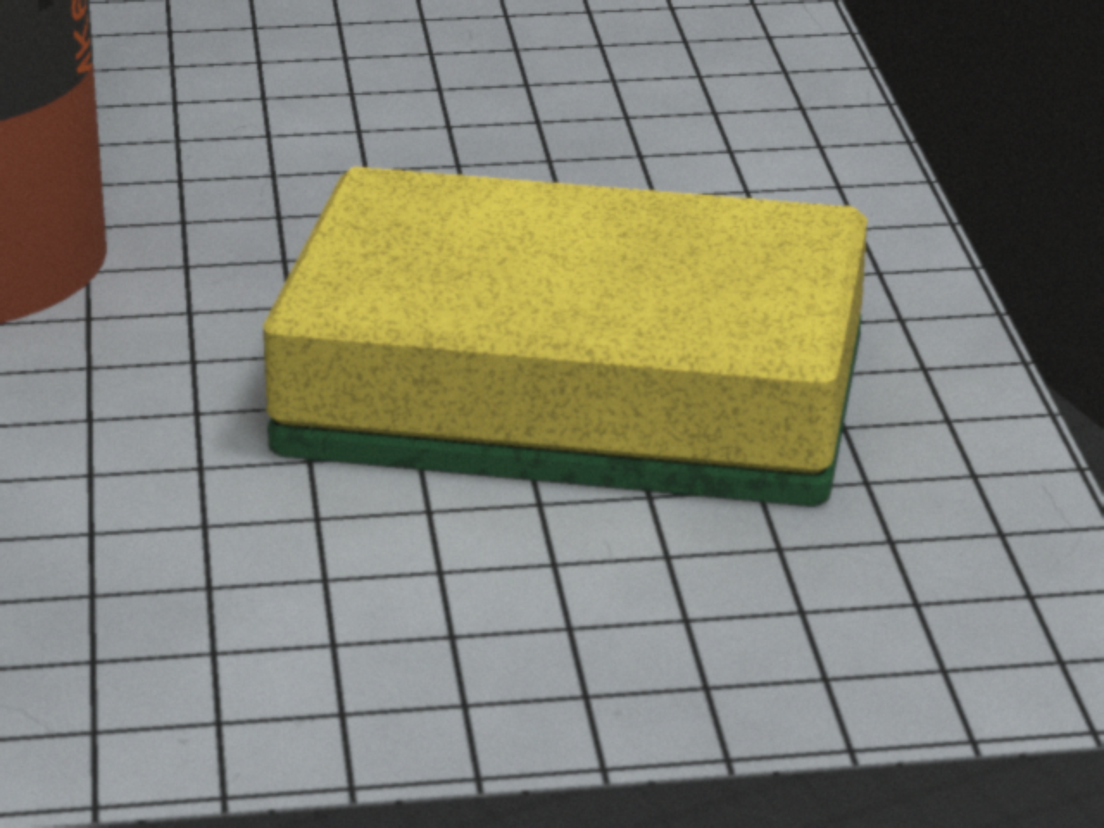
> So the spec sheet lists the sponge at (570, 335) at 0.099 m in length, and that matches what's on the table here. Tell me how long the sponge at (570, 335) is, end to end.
0.099 m
